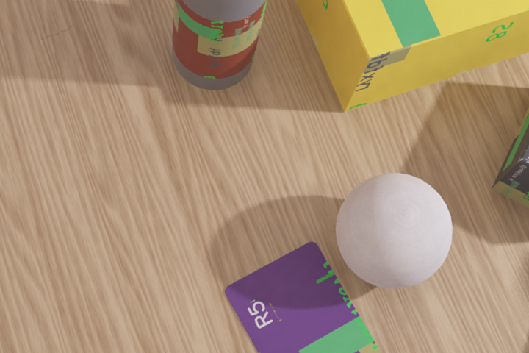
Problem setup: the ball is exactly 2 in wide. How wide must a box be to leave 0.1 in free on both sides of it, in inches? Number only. 2.2
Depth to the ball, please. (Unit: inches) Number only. 17.1
